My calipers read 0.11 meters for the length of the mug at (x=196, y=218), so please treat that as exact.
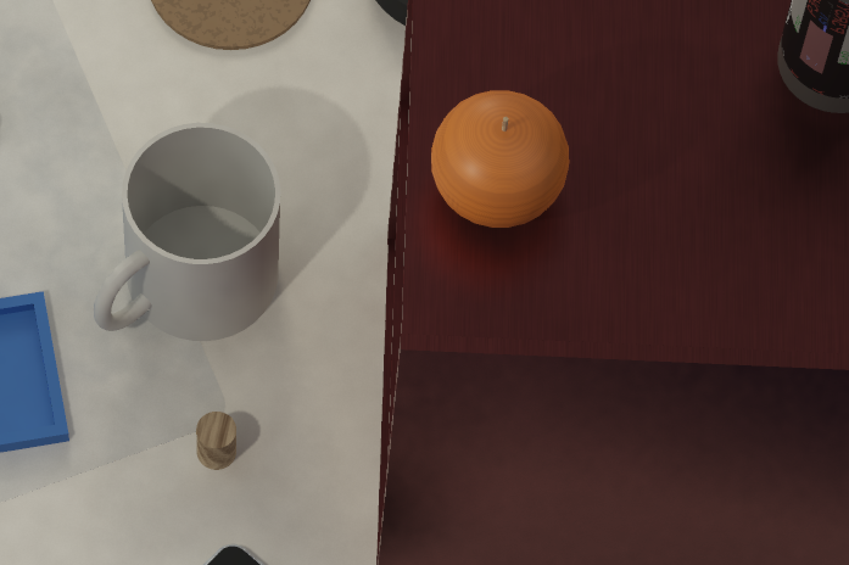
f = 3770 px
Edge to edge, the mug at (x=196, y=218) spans 0.08 meters.
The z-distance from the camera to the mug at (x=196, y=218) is 1.88 meters.
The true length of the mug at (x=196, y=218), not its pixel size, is 0.11 meters.
